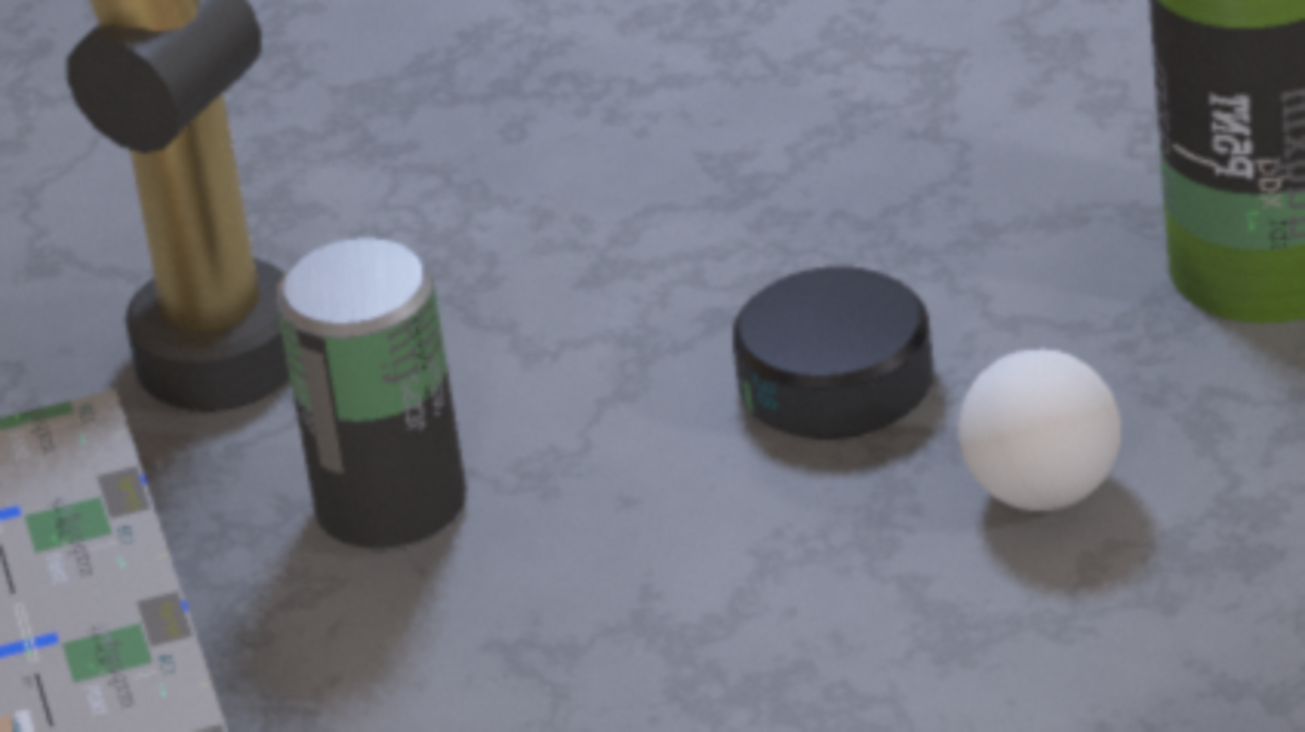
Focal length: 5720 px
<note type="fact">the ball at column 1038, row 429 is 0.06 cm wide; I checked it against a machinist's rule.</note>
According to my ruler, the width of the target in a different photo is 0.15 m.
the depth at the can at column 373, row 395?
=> 2.37 m
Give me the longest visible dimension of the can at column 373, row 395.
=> 0.13 m
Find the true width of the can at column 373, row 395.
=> 0.06 m
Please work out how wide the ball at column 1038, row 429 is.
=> 0.06 cm can't be right. It looks like about 0.06 m.
